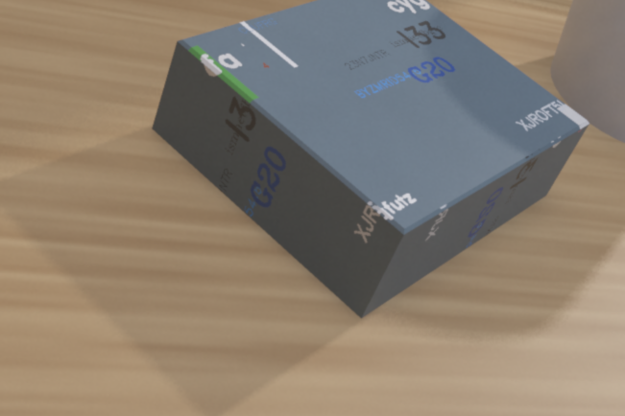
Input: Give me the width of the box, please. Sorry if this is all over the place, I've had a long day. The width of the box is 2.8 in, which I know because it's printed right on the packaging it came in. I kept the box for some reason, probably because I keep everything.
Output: 2.8 in
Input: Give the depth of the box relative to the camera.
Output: 8.6 in
